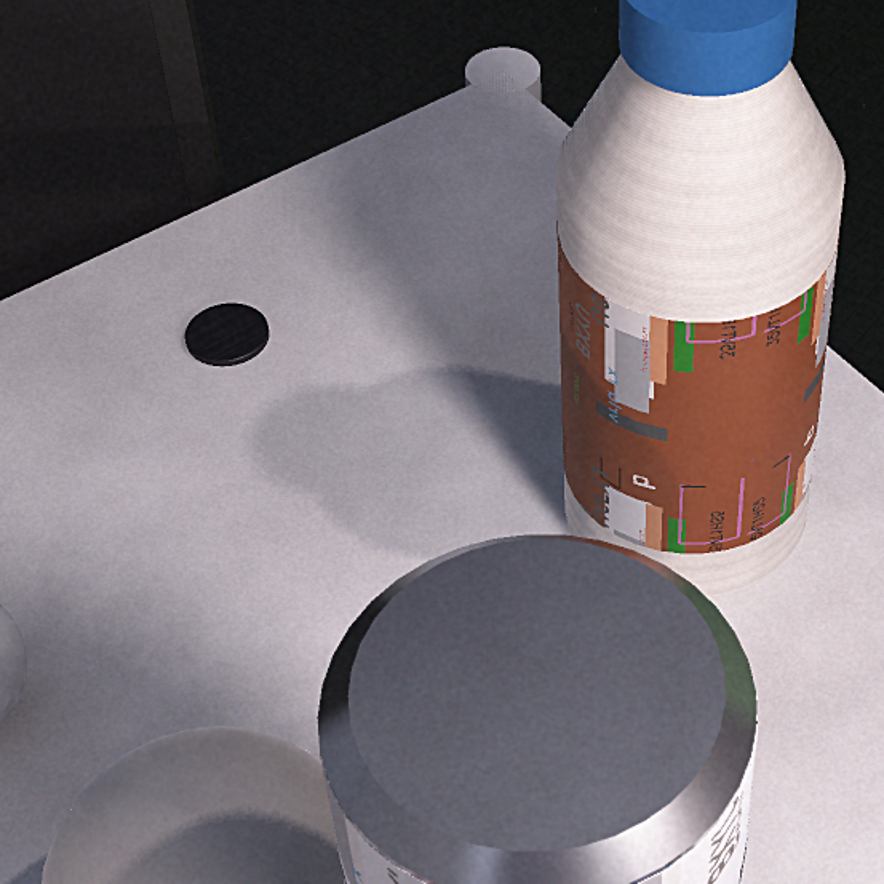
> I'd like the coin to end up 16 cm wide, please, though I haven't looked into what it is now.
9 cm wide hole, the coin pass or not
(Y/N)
Y
